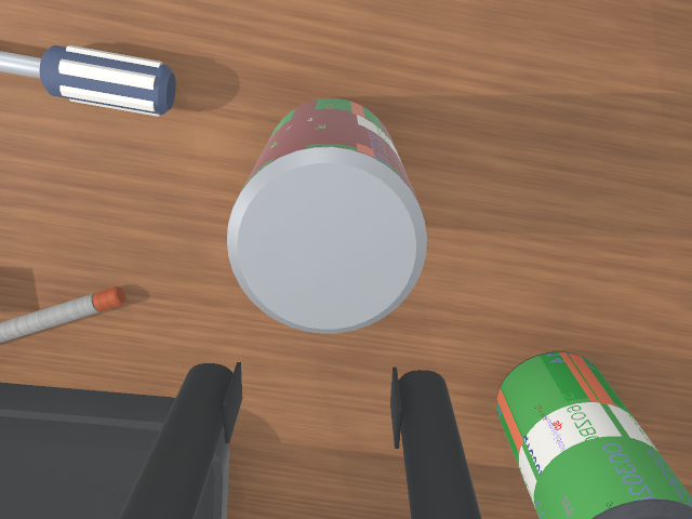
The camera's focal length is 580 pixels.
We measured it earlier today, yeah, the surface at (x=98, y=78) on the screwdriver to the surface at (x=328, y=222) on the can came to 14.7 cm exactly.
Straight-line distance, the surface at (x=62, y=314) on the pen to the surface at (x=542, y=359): 27.2 cm.
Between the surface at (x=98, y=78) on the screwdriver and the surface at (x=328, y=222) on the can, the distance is 14.7 cm.
